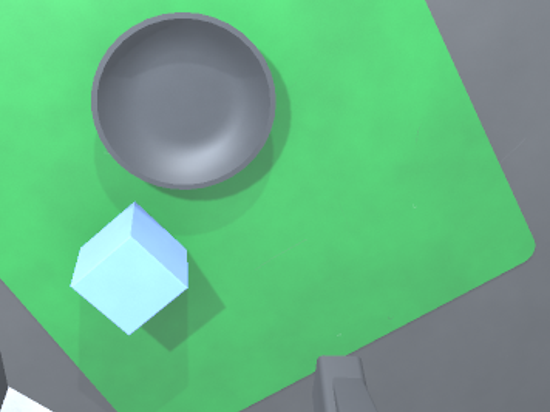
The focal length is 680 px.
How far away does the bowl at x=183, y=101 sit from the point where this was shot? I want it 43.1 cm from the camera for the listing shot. approx. 36.8 cm
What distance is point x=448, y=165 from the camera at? approx. 41 cm
